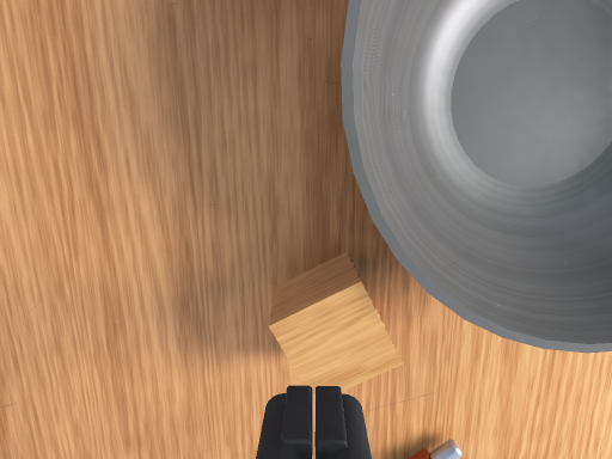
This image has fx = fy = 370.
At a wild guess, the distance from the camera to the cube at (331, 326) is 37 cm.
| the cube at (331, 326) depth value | 12.4 cm. |
